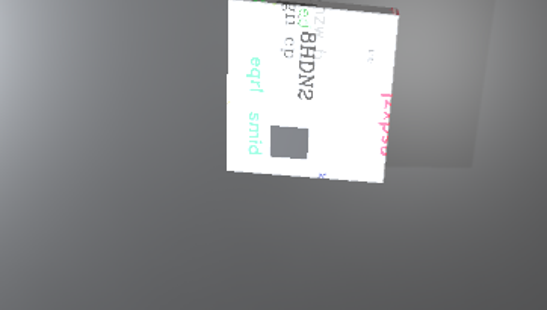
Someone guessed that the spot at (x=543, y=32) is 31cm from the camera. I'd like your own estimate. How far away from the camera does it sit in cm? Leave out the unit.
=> 42.6
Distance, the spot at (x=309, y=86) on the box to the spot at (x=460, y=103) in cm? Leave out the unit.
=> 9.4
